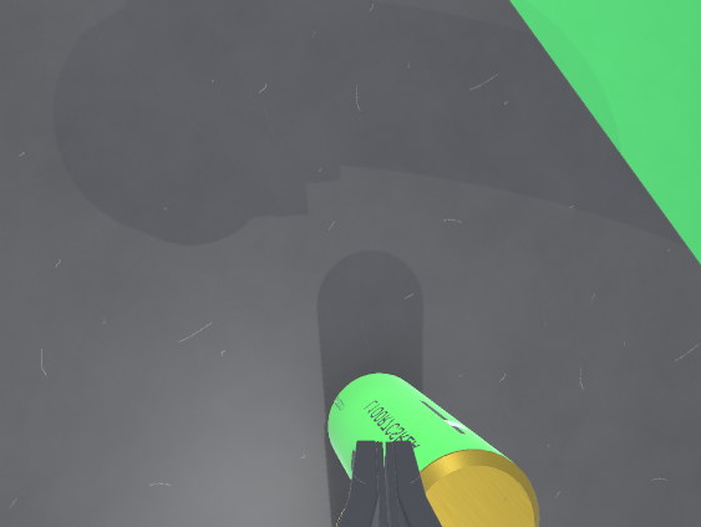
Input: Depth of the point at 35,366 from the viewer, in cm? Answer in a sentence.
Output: The camera sees the point at 35,366 at a depth of 31 cm.
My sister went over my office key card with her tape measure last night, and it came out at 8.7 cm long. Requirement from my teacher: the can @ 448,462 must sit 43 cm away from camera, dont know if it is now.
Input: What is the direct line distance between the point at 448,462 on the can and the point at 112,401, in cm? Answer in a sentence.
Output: A string stretched from the point at 448,462 on the can to the point at 112,401 would measure 18.2 cm.
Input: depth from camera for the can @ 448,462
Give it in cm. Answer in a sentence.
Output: The range from the camera to the can @ 448,462 is 21.5 cm.
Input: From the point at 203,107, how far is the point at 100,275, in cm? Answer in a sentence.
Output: Taking depth into account, the point at 203,107 and the point at 100,275 are 9.7 cm apart.
